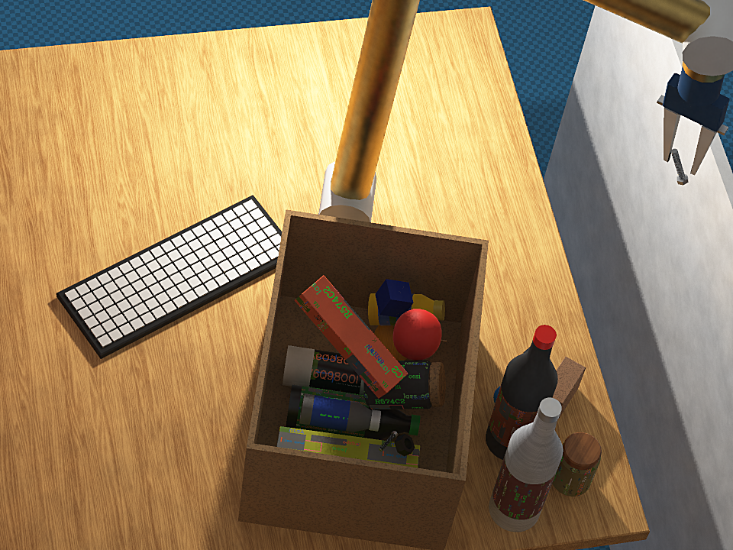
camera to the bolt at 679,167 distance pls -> ~2.97 m
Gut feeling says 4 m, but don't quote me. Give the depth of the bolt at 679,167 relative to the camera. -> ~2.97 m
